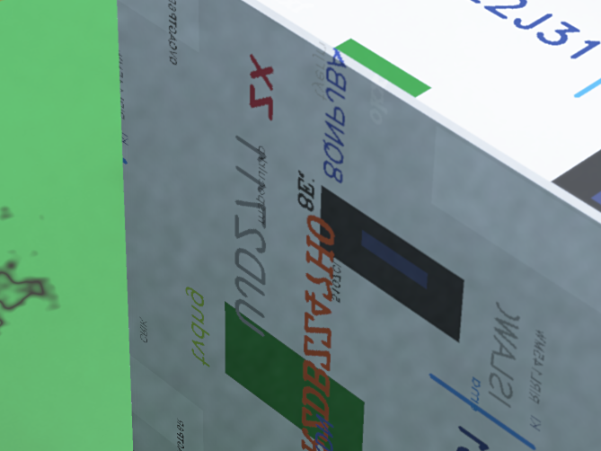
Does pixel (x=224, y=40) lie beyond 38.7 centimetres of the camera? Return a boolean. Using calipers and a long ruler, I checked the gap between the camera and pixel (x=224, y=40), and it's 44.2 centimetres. true
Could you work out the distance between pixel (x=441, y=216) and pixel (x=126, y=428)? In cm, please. 31.9 centimetres
